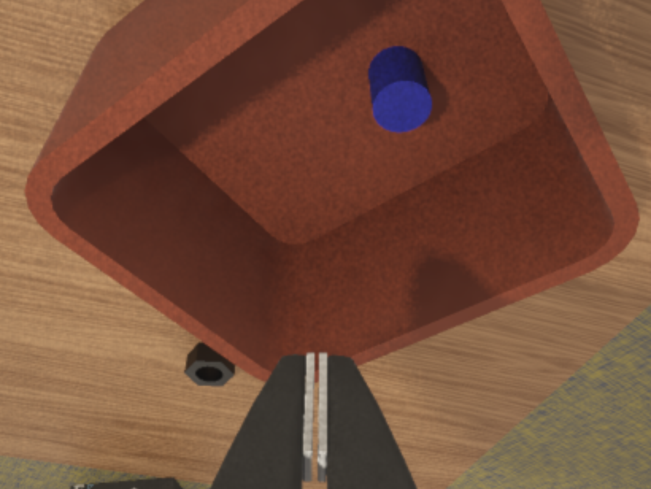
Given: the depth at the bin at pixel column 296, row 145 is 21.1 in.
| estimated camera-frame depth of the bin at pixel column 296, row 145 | 21.1 in |
